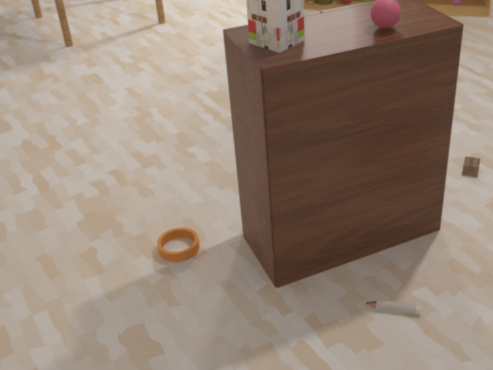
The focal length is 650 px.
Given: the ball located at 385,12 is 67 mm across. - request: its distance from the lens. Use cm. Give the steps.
True size ~ 6.7 cm, as given
Endpoints: (374, 23), (396, 2)
Apparent size = sqrt((396 - 374)**2 + (23 - 2)**2) = 30 px
Distance = focal length * true size / apparent size = 650 * 6.7 / 30 = 145.2 cm
